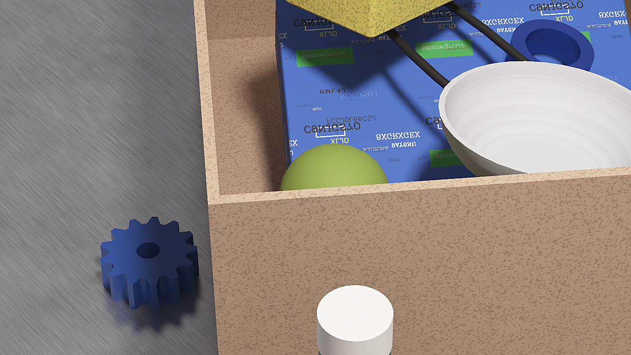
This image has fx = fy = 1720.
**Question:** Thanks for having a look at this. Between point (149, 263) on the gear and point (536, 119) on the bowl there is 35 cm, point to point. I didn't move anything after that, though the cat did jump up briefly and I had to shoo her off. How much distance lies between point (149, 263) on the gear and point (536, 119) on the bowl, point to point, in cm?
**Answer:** 35 cm

